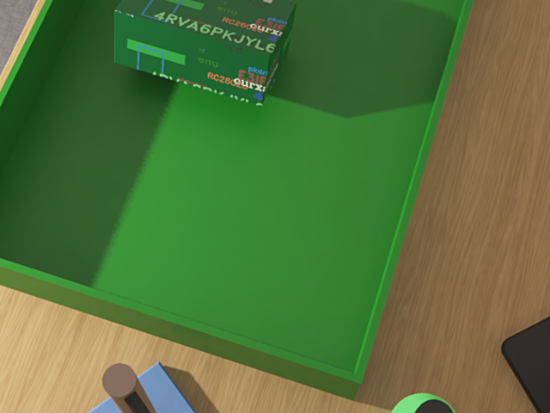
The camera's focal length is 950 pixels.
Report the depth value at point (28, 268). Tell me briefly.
Its depth is about 0.83 m.
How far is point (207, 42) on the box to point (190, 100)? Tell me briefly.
Approximately 0.091 m.
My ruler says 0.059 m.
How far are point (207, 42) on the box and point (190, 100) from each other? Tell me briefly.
It comes to 0.059 m.
